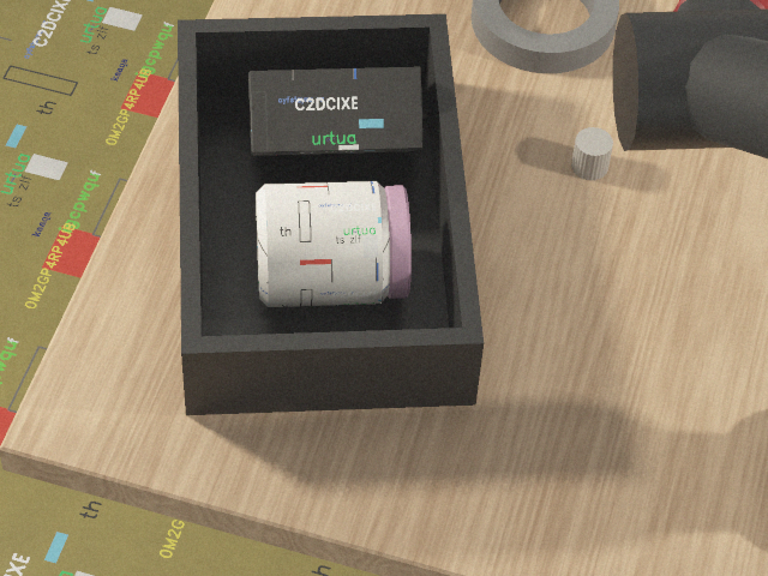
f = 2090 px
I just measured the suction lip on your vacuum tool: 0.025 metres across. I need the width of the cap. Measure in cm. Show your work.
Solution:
Distance ≈ 155.3 cm
Edge pixels: (573, 149), (610, 157)
Apparent span = √((610 - 573)² + (157 - 149)²) = 38 px
Real span = distance · apparent span / focal length = 155.3 · 38 / 2090 = 2.8 cm
